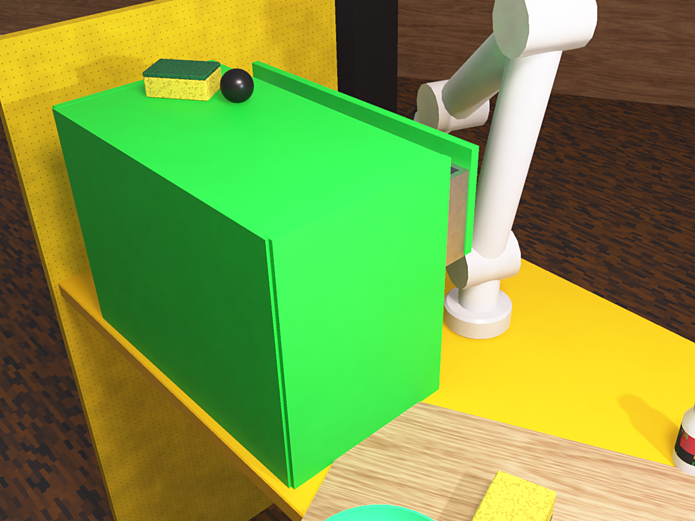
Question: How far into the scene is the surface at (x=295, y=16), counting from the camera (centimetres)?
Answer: 137.2

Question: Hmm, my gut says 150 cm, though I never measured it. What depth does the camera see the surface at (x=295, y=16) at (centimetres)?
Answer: 137.2

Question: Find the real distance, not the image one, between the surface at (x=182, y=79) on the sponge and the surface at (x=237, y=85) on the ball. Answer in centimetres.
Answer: 7.9

